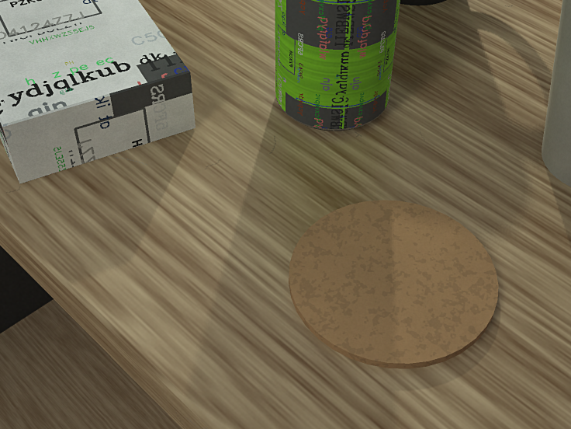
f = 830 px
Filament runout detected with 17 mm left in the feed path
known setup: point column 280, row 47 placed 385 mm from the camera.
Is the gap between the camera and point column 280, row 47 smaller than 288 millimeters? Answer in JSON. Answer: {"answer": false}
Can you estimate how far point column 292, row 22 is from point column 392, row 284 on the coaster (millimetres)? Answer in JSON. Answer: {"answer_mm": 123}
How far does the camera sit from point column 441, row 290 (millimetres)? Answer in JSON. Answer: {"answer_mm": 332}
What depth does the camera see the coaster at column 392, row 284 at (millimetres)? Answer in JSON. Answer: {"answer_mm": 335}
